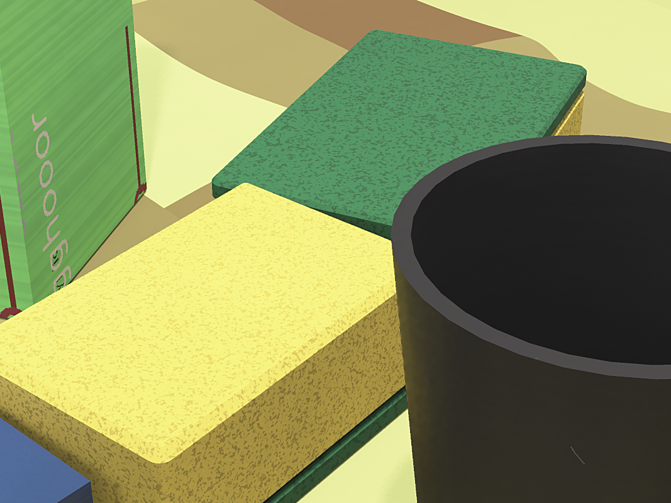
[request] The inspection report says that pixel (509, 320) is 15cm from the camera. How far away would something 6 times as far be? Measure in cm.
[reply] 90cm.
